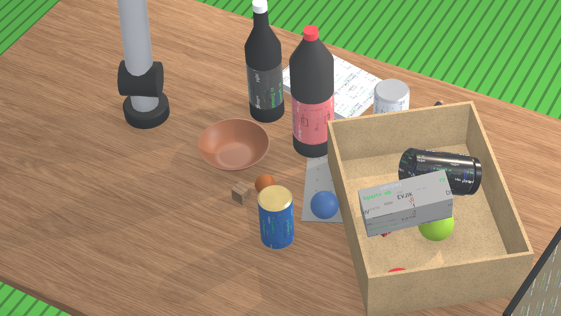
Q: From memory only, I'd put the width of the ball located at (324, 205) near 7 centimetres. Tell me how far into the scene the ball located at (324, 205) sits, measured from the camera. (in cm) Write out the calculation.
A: True size ≈ 5.5 cm
Edges: (314, 194), (334, 214)
Size in pixels = √((334 - 314)² + (214 - 194)²) = 28 px
Focal length ≈ 1070 px
Distance from the camera = focal length · true size / size in pixels = 1070 · 5.5 / 28 = 210.2 cm
